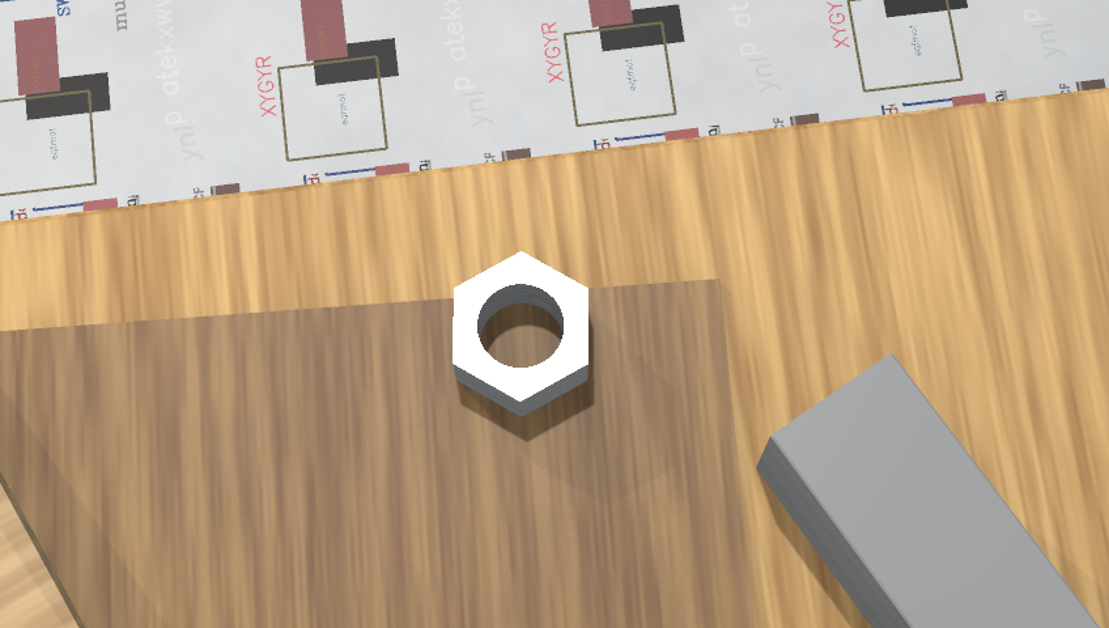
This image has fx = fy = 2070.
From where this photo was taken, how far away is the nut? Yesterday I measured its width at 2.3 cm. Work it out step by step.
True span ≈ 2.3 cm (given)
Edges: (454, 334), (587, 334)
Span in pixels = 587 − 454 = 133 px
Depth = focal length × true span ÷ span in pixels = 2070 × 2.3 ÷ 133 = 35.8 cm
